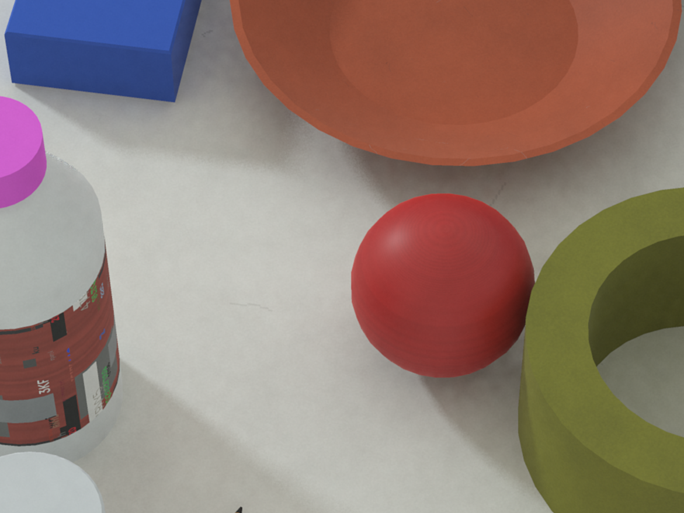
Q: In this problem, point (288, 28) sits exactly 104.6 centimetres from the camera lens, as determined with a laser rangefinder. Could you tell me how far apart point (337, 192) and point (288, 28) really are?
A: around 7.6 centimetres
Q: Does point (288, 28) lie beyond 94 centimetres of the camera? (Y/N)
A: Y
